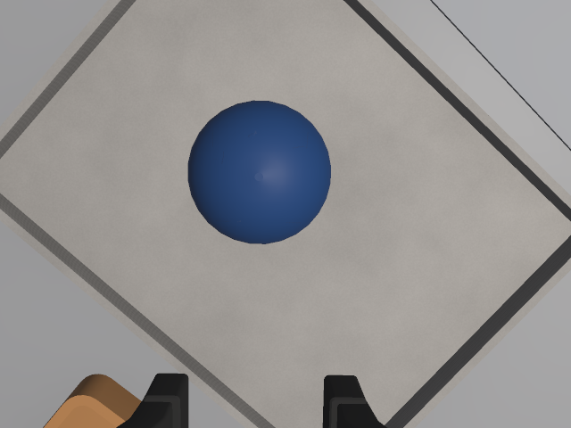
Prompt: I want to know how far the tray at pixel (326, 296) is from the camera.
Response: roughly 25 cm

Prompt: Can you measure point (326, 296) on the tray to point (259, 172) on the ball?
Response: roughly 8.8 cm

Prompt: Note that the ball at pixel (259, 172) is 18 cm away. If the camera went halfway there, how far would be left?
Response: 9 cm

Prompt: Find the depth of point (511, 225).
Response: roughly 24.3 cm

